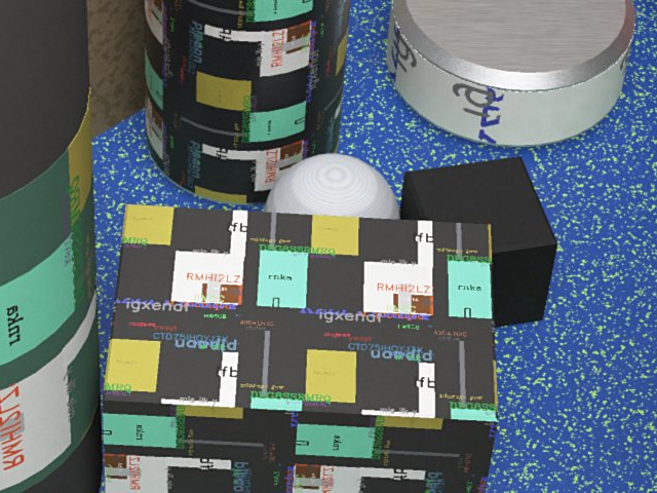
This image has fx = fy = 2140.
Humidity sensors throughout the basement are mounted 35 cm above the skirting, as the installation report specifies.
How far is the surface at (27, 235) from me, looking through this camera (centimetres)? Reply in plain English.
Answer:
It's about 51.6 cm away.
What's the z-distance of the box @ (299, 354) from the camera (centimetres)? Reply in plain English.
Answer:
Depth: 59.5 cm.
